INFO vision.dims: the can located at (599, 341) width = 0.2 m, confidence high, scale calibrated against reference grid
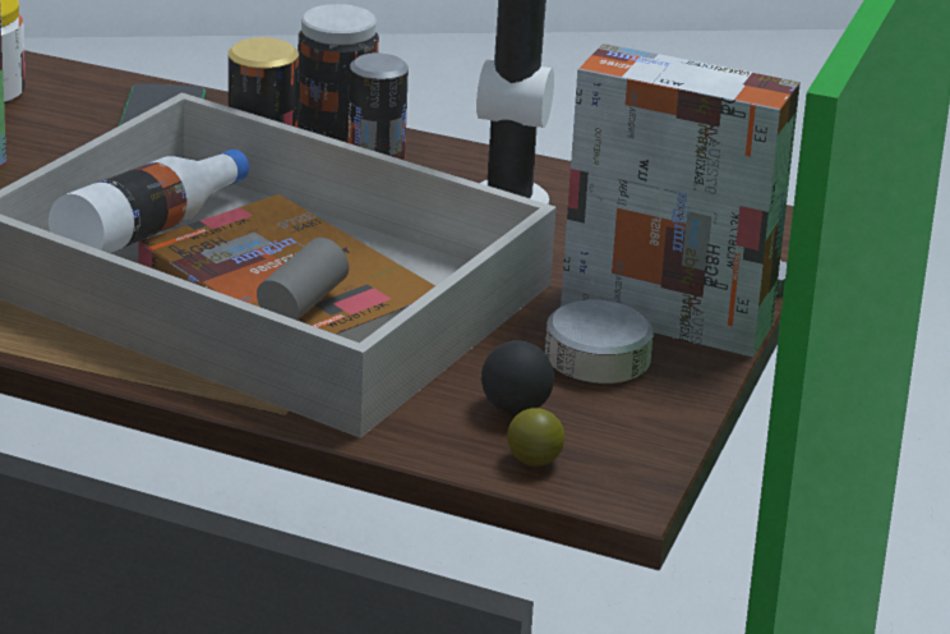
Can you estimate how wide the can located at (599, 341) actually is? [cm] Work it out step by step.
True size = 20.0 cm (given)
No estimate is needed, so the answer is 20.0 cm.
